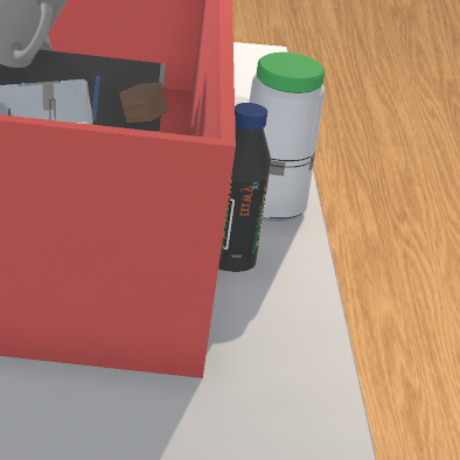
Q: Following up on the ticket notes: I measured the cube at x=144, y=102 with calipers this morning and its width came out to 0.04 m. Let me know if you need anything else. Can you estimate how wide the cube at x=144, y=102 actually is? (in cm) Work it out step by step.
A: Actual size = 4.0 cm (from the question)
No estimate is needed, so the answer is 4.0 cm.
